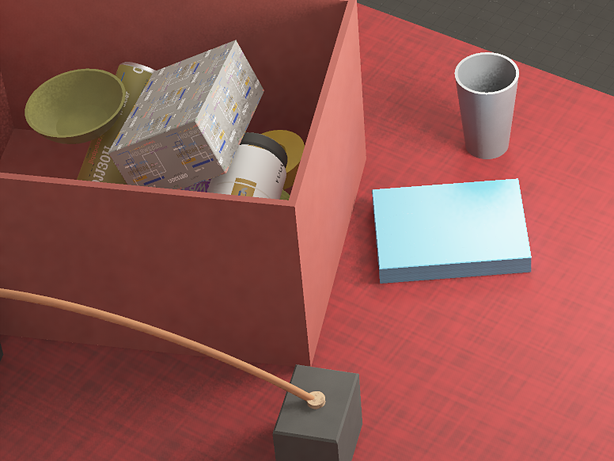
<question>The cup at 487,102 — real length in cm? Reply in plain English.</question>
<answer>It comes to about 11 centimetres.</answer>
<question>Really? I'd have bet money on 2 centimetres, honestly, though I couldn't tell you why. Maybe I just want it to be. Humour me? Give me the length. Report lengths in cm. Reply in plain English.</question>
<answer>Estimated 11 centimetres.</answer>
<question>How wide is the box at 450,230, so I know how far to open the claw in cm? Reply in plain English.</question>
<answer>Around 15 centimetres, I'd say.</answer>
